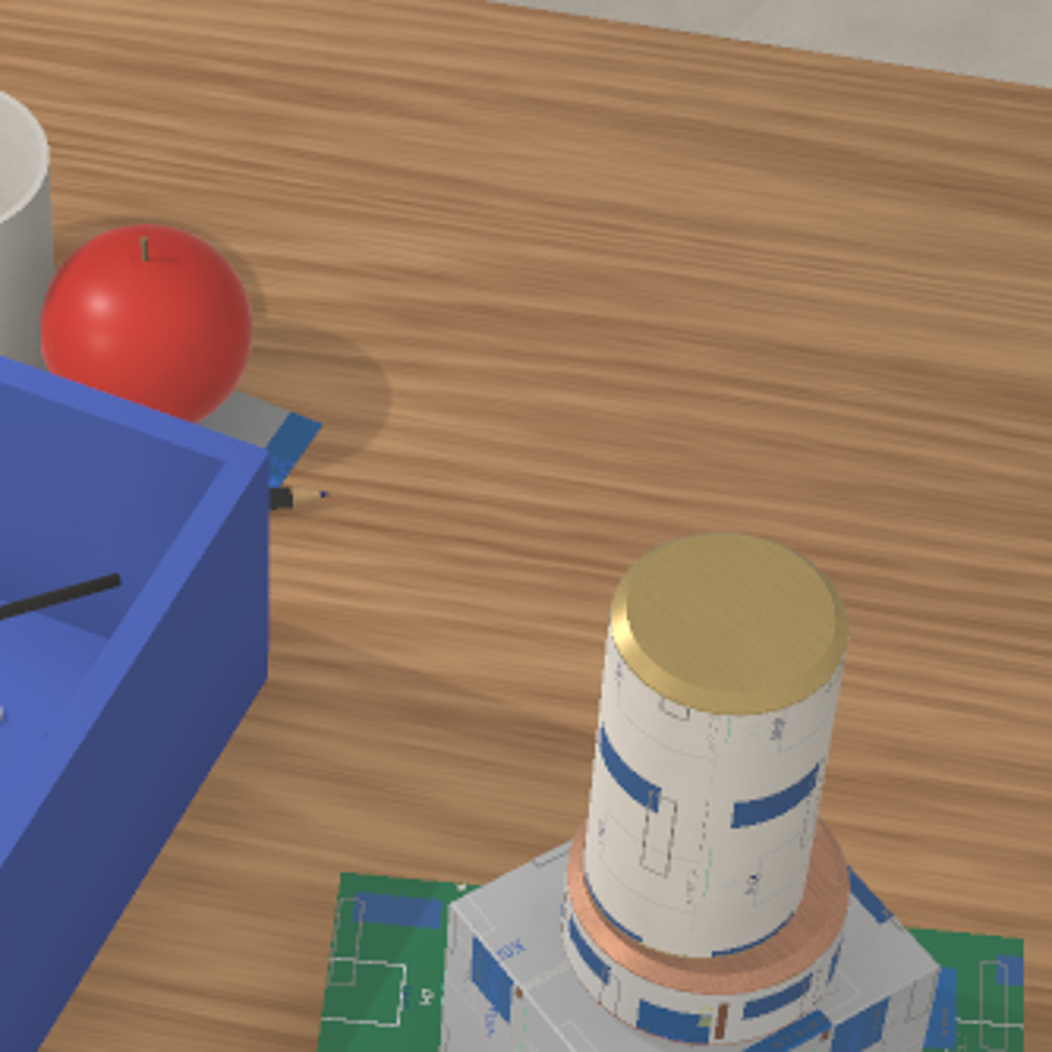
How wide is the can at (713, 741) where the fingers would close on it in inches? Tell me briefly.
That'd be about 2.5 inches.
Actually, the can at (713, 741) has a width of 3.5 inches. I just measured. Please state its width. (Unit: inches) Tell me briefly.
3.5 inches wide.
